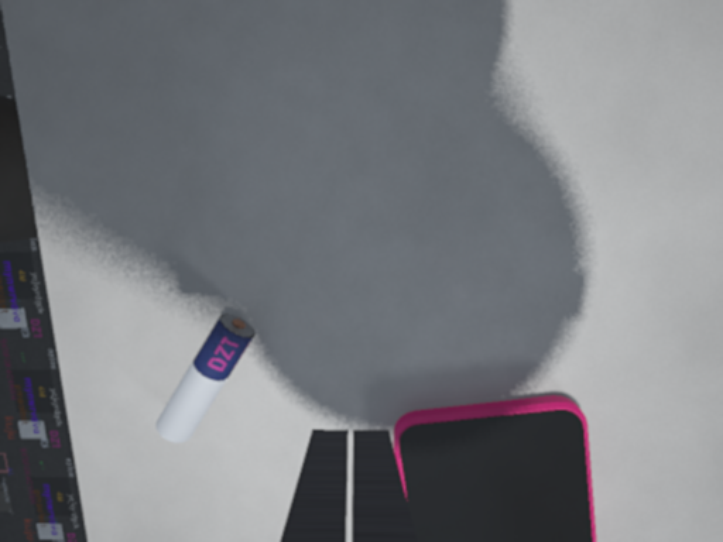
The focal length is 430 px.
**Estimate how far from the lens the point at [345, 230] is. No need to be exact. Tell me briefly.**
Close to 15 cm.

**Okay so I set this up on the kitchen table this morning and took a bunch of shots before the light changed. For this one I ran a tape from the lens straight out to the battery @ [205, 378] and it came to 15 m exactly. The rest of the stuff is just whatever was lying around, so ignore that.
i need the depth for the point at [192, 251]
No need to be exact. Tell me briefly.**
It's 16 cm away.

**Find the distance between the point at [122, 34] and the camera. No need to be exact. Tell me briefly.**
Somewhere near 15 cm.

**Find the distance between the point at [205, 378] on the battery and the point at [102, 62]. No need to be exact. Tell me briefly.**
I get 12 cm.

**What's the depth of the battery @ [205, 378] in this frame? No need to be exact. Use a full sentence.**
Roughly 15 cm. The 15 m figure must have the wrong number or unit.

